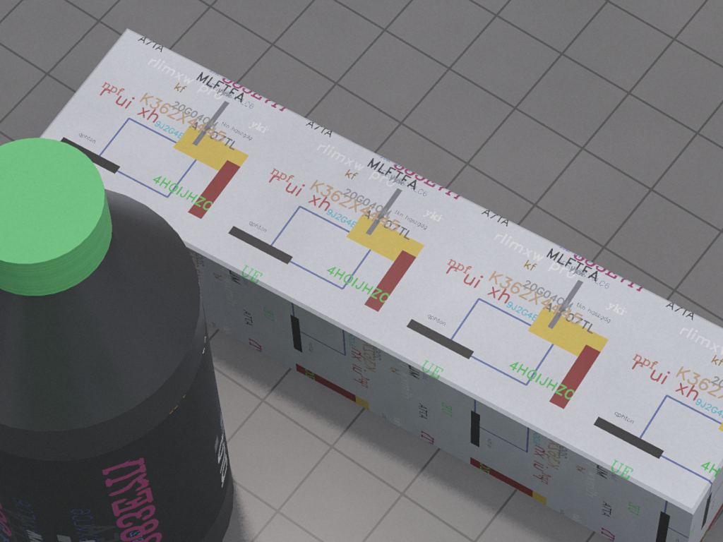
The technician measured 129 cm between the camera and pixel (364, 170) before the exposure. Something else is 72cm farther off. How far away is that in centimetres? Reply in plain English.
That would be 201cm.
